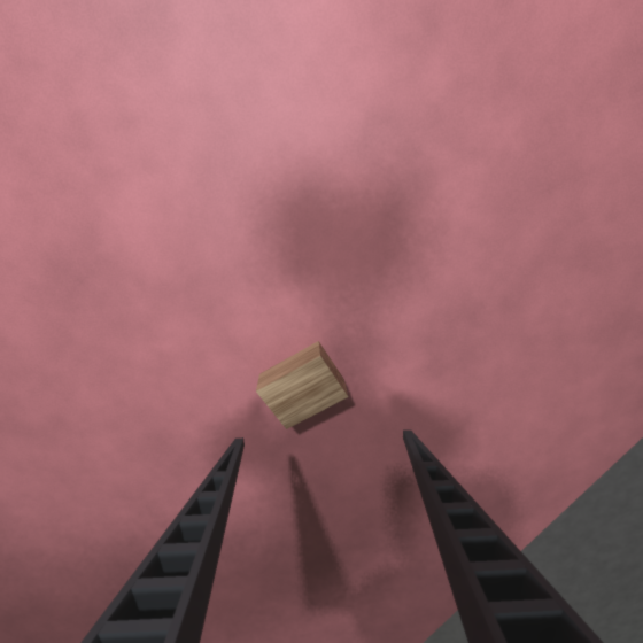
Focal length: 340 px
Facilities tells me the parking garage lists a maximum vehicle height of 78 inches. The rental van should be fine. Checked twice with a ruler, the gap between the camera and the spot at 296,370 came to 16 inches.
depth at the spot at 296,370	16 inches
